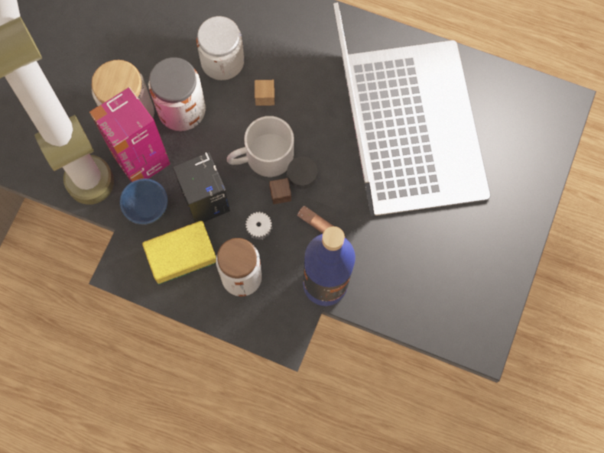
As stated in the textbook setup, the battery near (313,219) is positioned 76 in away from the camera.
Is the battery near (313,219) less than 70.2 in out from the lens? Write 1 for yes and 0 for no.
0
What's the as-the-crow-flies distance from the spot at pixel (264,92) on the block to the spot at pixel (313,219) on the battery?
~12.4 in.
